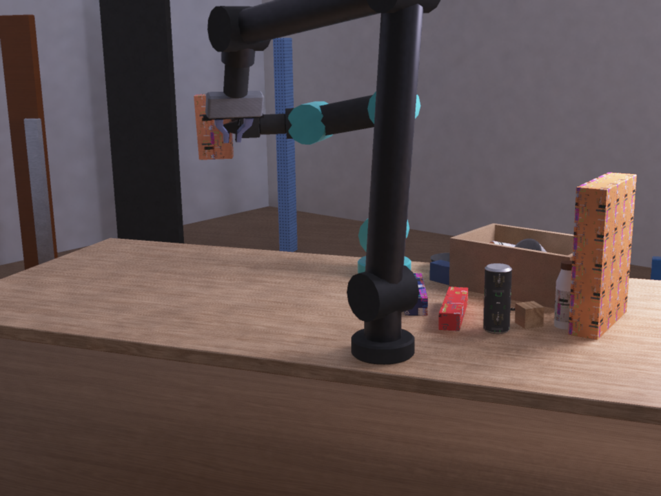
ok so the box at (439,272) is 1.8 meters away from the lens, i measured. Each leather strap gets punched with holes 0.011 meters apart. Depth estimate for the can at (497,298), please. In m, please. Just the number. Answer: 1.47
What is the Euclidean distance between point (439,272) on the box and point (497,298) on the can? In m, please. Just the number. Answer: 0.34
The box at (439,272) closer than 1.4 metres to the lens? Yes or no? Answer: no
